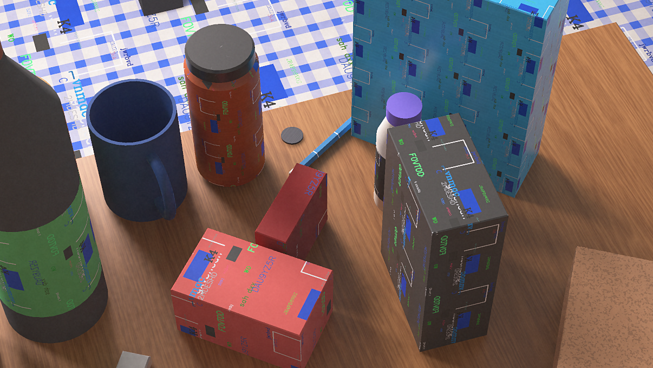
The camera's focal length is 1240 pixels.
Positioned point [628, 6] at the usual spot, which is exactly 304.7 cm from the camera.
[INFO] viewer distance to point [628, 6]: 304.7 cm
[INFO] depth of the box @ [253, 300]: 116.8 cm
